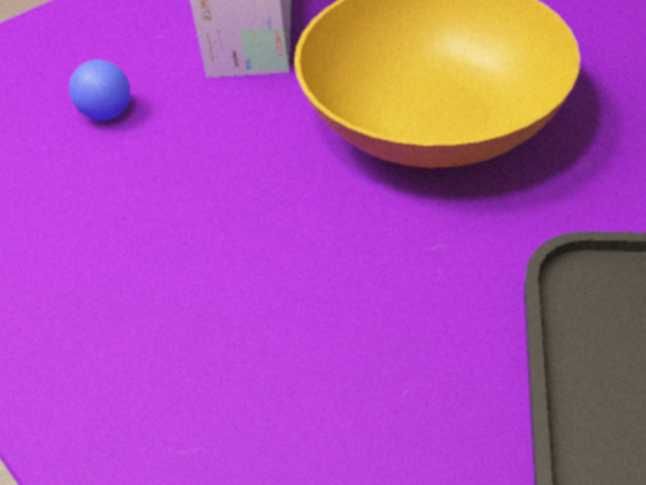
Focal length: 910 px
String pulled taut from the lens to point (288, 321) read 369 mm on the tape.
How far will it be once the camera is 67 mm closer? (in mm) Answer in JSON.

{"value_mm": 302}

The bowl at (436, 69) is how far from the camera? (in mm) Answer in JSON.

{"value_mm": 470}

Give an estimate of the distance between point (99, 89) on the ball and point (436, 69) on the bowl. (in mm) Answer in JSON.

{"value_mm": 168}

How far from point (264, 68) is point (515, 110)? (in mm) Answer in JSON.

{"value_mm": 134}

